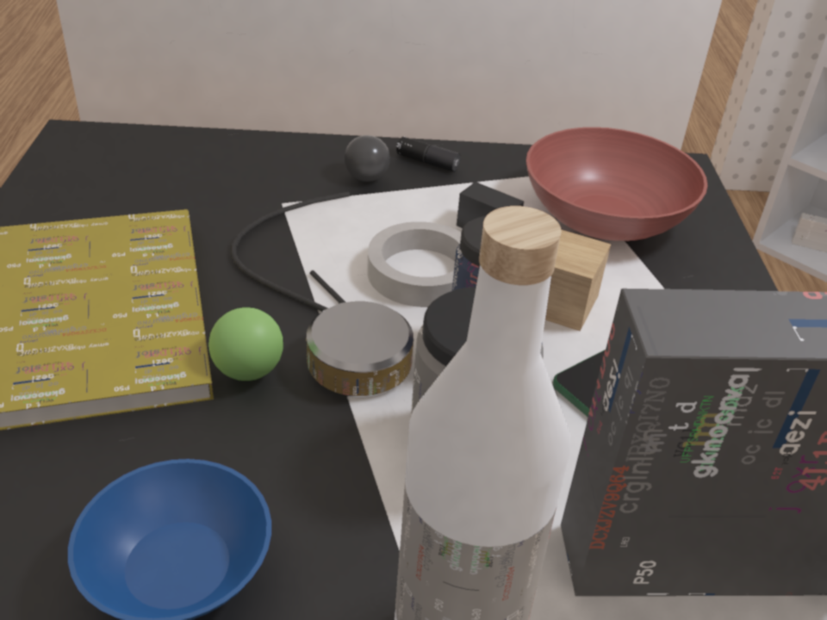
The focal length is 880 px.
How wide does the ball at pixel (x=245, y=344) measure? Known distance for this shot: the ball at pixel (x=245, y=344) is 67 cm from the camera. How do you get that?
Distance = 67.0 cm, as given
Edge pixels: (220, 370), (272, 318)
Size in the image = √((272 - 220)² + (370 - 318)²) = 74 px
Real size = distance × size in the image / focal length = 67.0 × 74 / 880 = 5.6 cm
